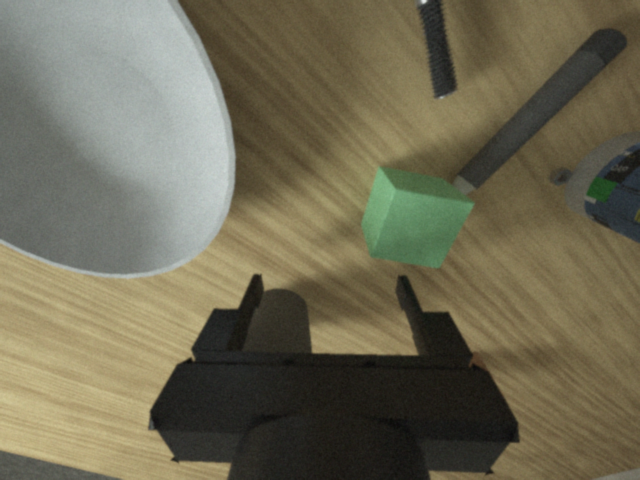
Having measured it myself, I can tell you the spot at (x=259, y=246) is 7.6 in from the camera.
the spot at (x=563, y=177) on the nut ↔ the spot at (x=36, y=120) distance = 12.8 in
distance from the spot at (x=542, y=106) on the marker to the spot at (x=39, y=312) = 16.6 in
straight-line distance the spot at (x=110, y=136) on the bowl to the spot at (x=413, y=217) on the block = 7.3 in
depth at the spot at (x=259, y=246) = 7.6 in
